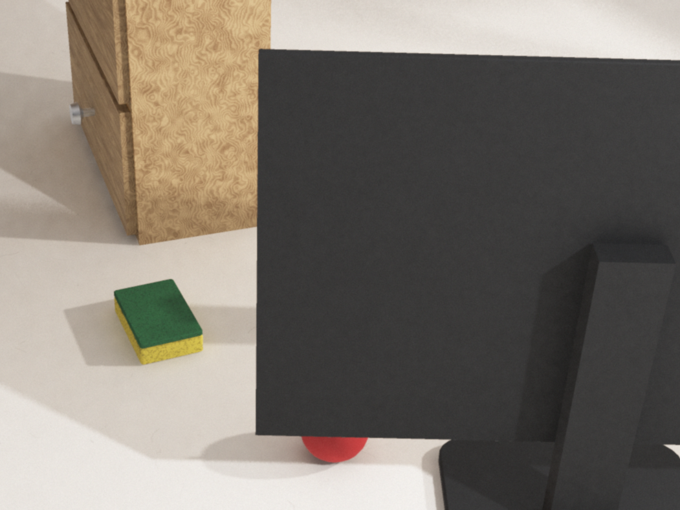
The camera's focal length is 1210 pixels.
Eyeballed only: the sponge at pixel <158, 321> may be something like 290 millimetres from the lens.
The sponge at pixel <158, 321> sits 1208 millimetres from the camera.
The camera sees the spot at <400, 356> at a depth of 946 millimetres.
